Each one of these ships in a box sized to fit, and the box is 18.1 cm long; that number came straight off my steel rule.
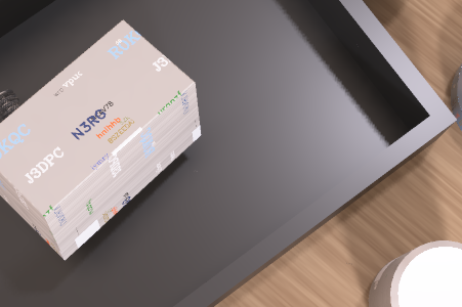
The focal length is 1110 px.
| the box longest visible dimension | 18.1 cm |
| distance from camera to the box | 88.2 cm |
